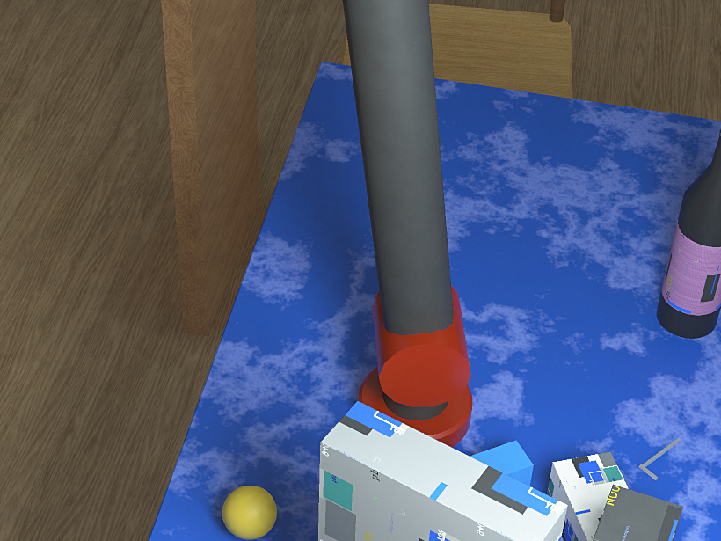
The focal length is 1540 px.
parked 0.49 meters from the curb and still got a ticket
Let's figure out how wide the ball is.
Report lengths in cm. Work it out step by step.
Depth ≈ 159.4 cm
Opposite edges: (222, 512), (276, 512)
Span in the image = 276 − 222 = 54 px
True span = depth × span in the image / focal length = 159.4 × 54 / 1540 = 5.6 cm
